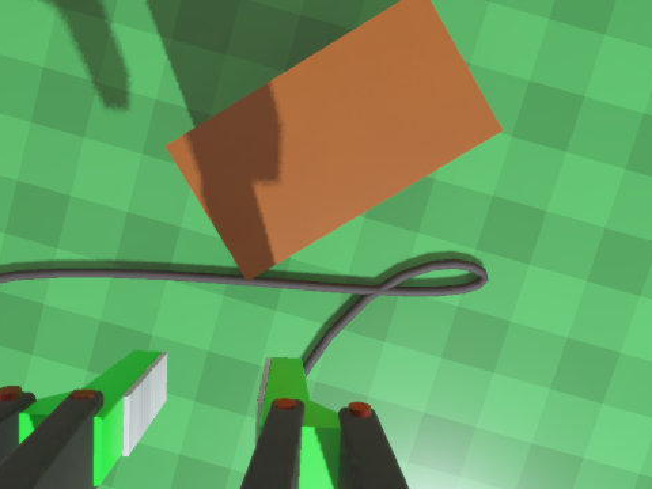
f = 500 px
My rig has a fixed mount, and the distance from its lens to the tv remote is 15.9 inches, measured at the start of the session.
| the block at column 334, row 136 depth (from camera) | 6.1 inches |
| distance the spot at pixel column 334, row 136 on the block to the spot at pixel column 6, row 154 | 6.1 inches |
